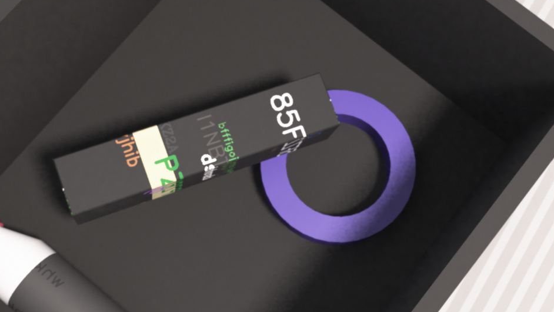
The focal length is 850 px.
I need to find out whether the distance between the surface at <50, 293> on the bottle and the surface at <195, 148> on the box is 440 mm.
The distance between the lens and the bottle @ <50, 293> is 569 mm.
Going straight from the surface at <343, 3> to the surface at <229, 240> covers 196 mm.
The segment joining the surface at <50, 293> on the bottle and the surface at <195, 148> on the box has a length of 136 mm.
